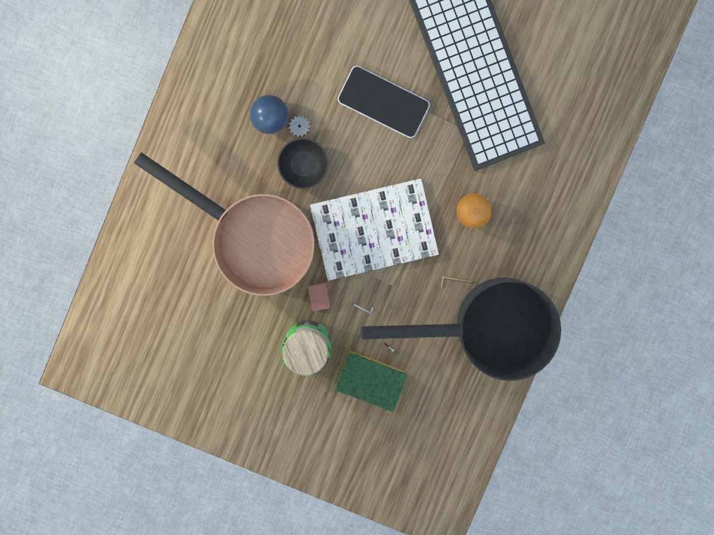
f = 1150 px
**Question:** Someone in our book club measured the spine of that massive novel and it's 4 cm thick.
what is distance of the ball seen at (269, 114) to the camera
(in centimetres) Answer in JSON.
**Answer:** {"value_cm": 193}

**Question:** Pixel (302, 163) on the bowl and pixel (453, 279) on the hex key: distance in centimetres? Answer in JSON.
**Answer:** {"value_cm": 33}

